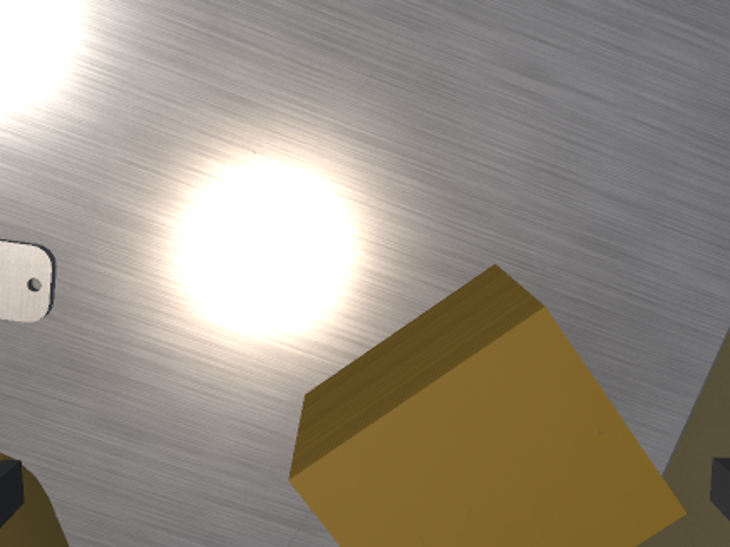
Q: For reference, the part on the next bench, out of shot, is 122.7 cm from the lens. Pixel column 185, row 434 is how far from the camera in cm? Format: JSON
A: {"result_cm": 19.6}
